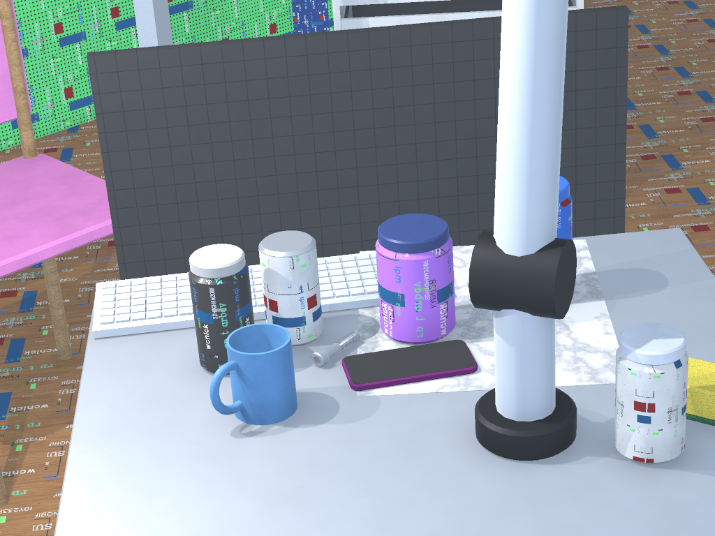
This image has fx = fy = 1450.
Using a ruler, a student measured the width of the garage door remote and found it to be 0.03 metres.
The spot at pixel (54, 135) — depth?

4.35 metres

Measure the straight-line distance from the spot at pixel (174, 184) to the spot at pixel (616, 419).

0.95 metres

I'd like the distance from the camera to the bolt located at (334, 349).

1.65 metres

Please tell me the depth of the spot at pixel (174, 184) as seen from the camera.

2.18 metres

